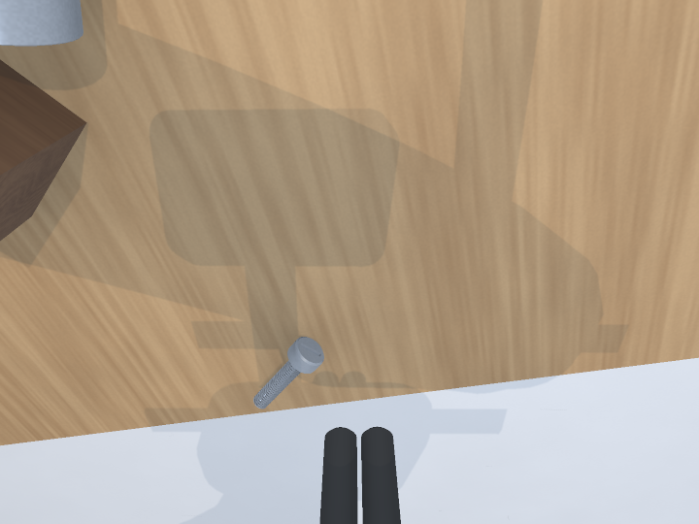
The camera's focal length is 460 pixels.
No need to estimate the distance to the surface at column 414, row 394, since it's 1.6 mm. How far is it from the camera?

That 1.6 mm doesn't fit this picture. I'd estimate 170 mm.

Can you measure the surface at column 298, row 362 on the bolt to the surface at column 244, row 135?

72 mm

